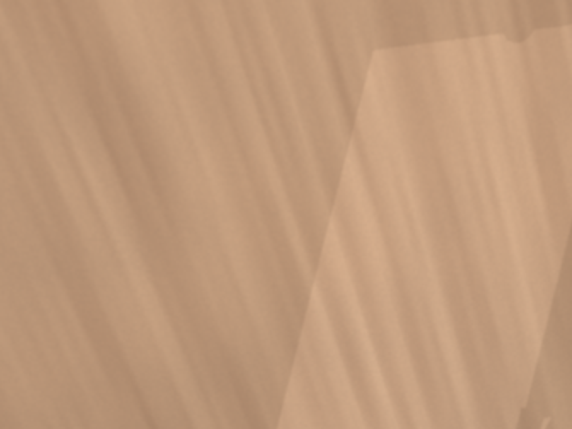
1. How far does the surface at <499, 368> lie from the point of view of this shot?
112 mm.
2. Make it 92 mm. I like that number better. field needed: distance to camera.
112 mm.
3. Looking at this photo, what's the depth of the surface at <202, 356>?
107 mm.
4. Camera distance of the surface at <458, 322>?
109 mm.
